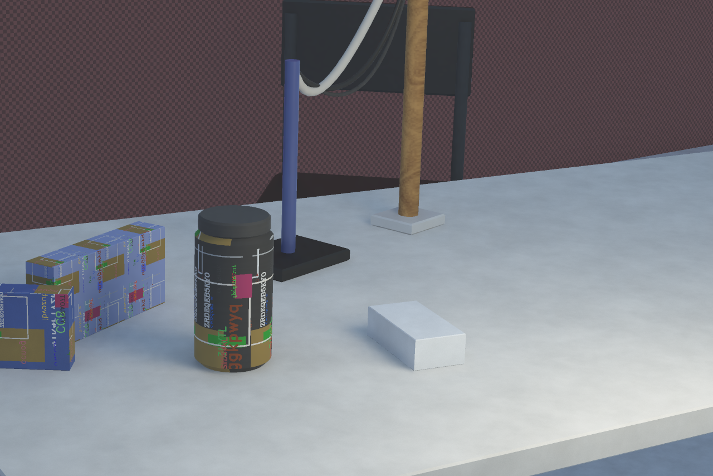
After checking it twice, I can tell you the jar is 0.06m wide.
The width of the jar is 0.06m.
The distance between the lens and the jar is 1.14m.
